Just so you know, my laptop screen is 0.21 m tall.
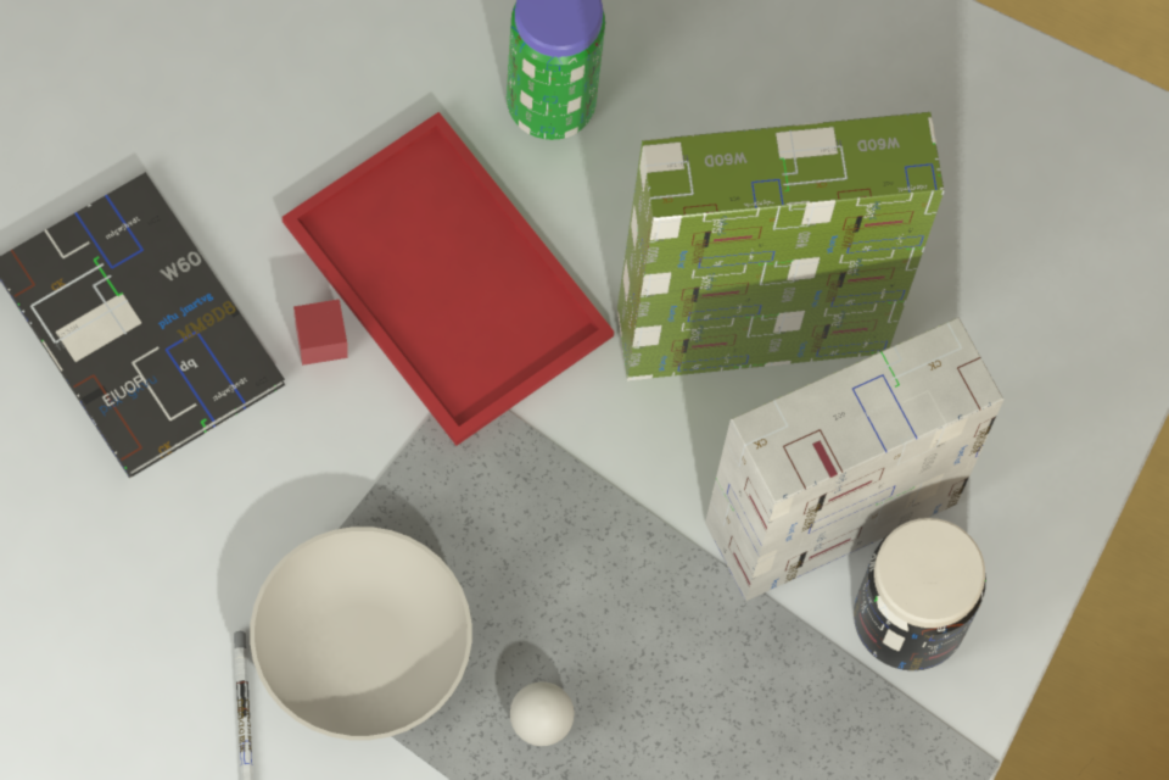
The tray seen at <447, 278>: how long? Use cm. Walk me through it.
Distance ≈ 264.3 cm
Edge pixels: (361, 164), (536, 390)
Size in the image = √((536 − 361)² + (390 − 164)²) = 286 px
Focal length ≈ 3790 px
Actual size = distance × size in the image ÷ focal length = 264.3 × 286 ÷ 3790 = 19.9 cm
